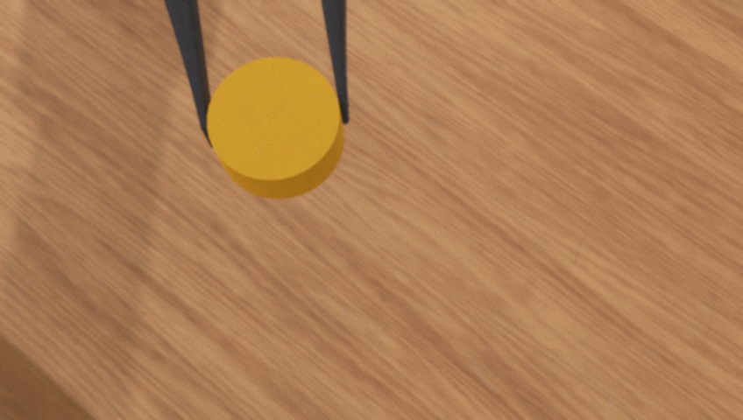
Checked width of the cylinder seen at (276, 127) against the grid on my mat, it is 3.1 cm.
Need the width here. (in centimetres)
3.1 cm
